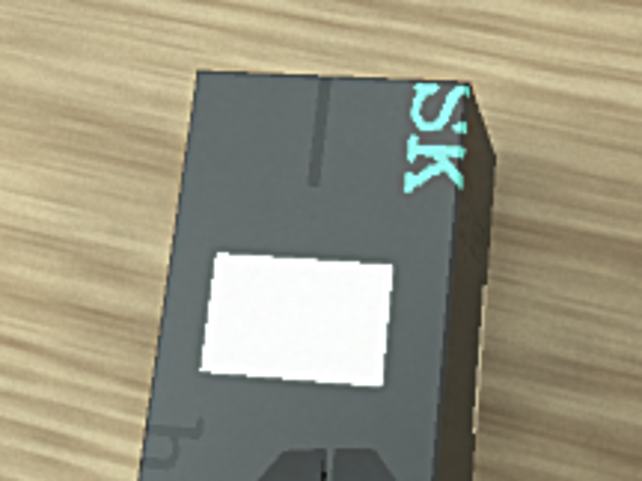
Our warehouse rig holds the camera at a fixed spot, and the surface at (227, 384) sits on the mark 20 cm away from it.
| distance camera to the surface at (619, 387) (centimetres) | 24.3 |
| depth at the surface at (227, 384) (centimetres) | 20 |
